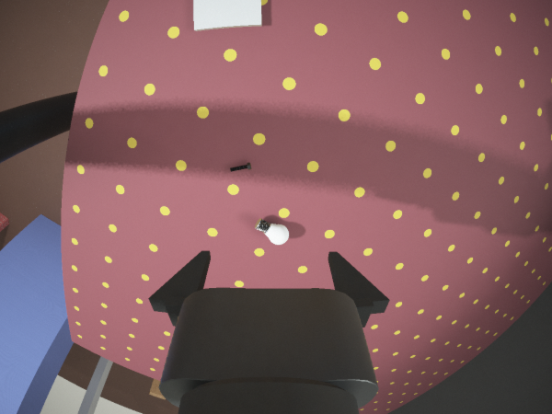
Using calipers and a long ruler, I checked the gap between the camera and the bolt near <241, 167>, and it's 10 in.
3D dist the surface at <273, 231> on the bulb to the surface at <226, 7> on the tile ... 9 in.
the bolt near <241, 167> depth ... 10 in.
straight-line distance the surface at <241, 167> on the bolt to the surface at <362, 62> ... 6 in.
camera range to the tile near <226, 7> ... 7 in.
